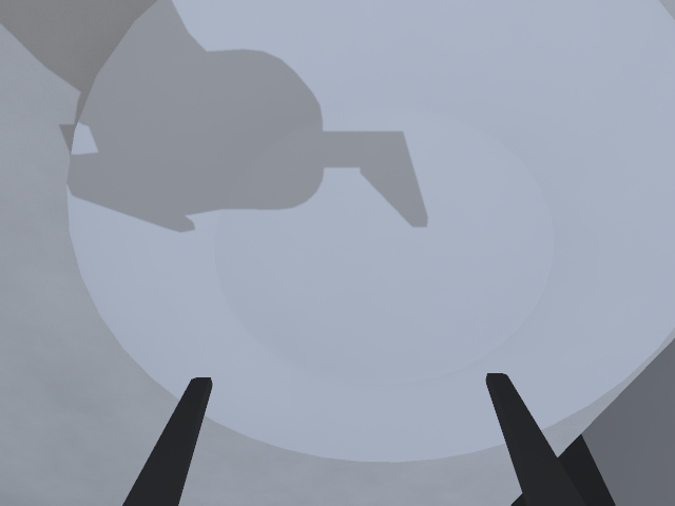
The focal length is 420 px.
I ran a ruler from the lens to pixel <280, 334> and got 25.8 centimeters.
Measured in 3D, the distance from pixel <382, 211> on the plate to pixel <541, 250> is 8.6 centimeters.
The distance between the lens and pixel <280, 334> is 25.8 centimeters.
